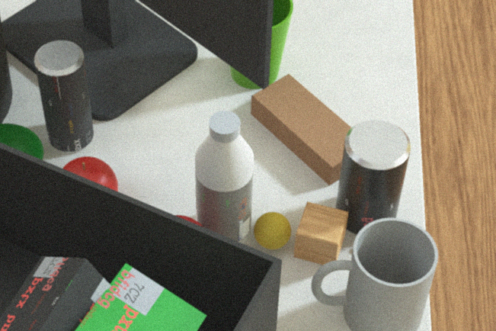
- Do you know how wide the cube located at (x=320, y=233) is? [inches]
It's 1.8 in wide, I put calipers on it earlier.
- 1.8 in.
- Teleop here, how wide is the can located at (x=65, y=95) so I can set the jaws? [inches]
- 2 in.
